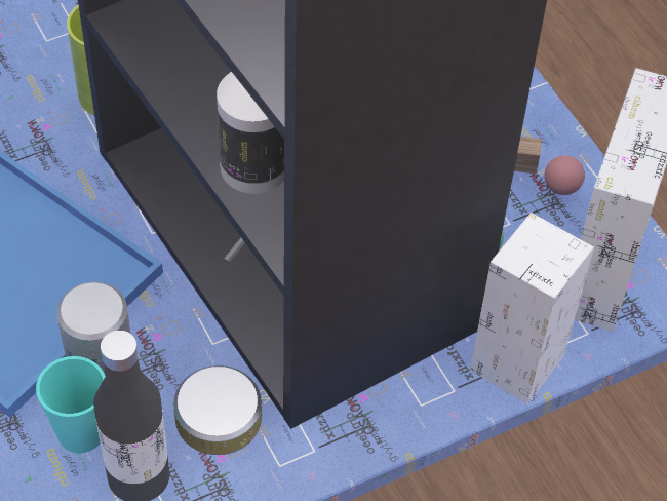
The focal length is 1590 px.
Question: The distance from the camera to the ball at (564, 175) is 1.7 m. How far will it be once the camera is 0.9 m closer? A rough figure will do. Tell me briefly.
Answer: Going by the figure you gave, it's 0.8 m.

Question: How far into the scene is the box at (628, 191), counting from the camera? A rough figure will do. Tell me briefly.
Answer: 1.5 m.

